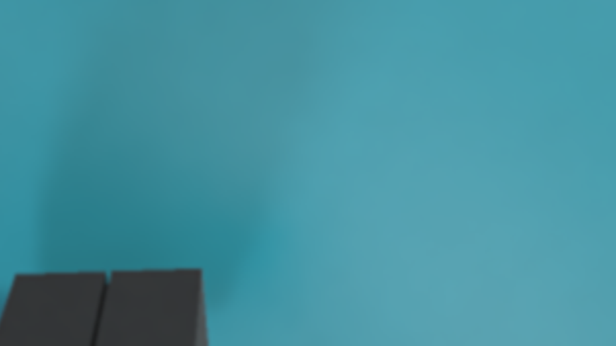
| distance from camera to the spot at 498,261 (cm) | 13 |
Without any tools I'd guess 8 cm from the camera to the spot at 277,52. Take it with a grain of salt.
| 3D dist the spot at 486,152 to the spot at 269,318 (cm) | 4 |
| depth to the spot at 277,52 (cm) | 12 |
